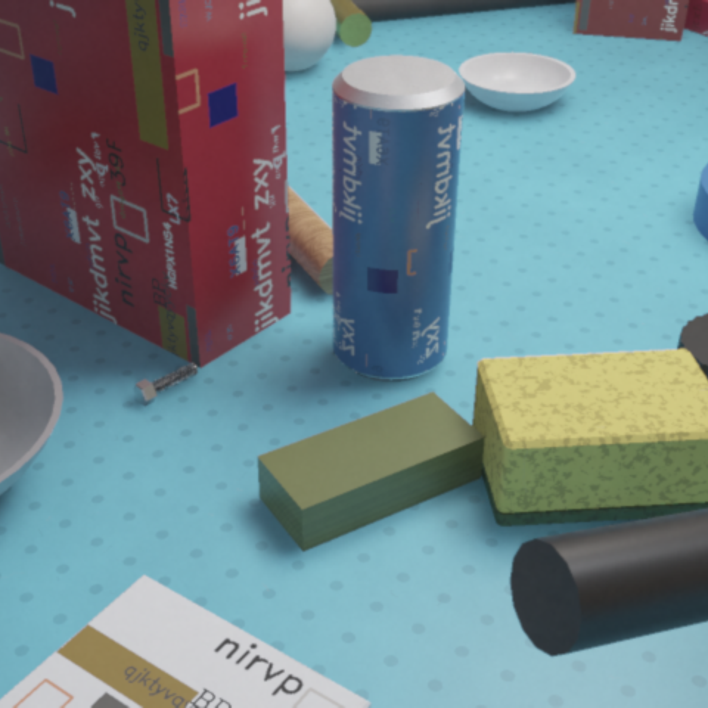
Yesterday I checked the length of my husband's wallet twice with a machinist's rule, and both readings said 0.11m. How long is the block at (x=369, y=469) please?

Around 0.086m.

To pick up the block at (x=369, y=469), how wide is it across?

Around 0.04m.

